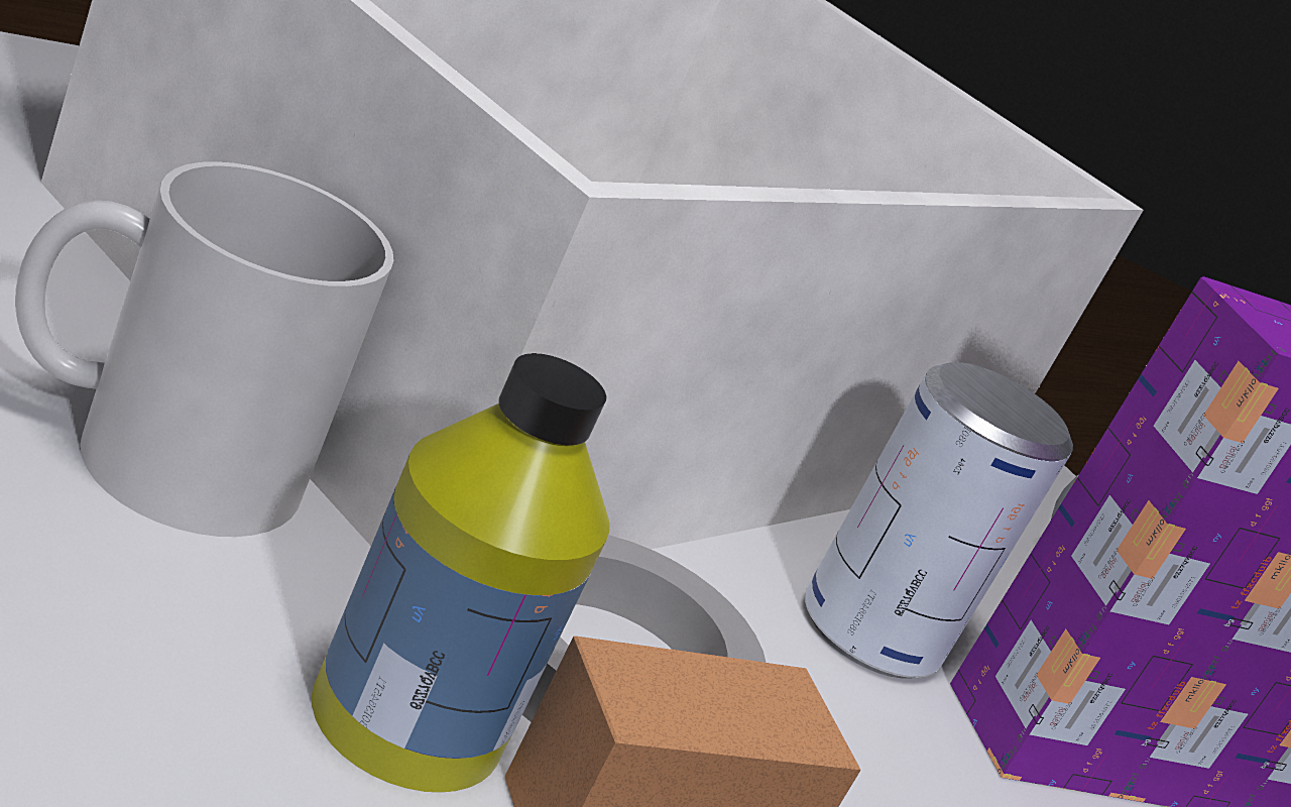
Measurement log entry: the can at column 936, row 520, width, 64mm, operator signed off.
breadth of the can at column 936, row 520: 64mm
